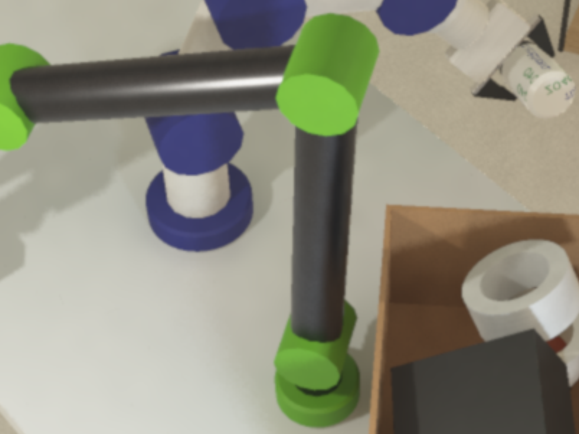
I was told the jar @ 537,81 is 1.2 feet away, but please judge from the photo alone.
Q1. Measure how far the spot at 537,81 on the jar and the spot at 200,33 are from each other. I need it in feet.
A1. 1.4

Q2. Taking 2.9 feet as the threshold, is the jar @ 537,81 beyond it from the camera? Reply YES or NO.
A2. YES

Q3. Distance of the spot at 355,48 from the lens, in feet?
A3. 4.1

